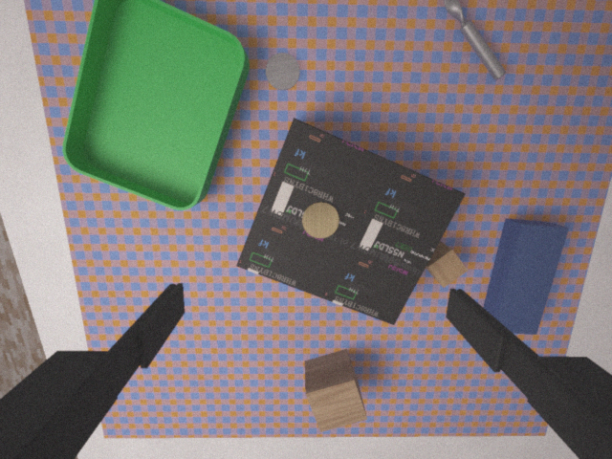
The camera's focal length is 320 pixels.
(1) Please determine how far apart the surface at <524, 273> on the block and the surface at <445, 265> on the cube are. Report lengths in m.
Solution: 0.066 m
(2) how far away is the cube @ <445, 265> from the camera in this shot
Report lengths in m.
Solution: 0.253 m
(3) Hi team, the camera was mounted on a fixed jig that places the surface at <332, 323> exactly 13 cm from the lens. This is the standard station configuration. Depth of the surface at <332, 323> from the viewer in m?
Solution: 0.13 m
